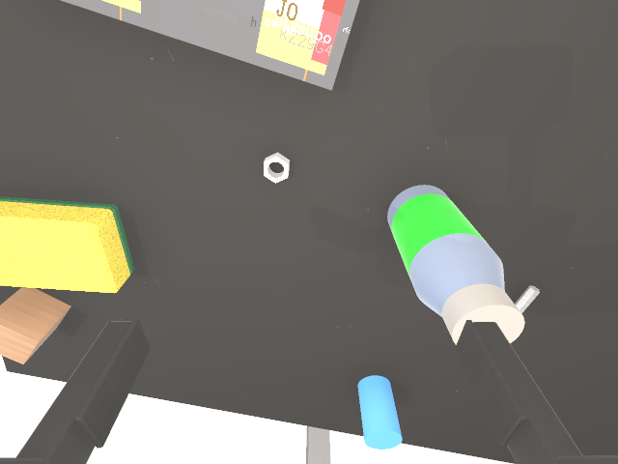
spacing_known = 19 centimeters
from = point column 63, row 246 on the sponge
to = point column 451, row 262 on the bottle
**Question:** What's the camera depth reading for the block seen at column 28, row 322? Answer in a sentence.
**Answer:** The distance from the camera to the block seen at column 28, row 322 is 19.8 centimeters.

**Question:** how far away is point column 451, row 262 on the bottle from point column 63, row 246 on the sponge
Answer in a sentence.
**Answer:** Between point column 63, row 246 on the sponge and point column 451, row 262 on the bottle, the distance is 19 centimeters.

